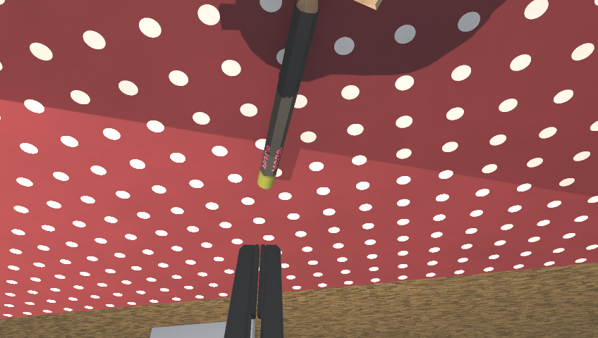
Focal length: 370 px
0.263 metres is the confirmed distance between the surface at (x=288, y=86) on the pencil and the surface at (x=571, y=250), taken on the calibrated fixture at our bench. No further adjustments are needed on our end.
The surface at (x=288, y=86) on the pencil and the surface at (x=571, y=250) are 0.263 metres apart.
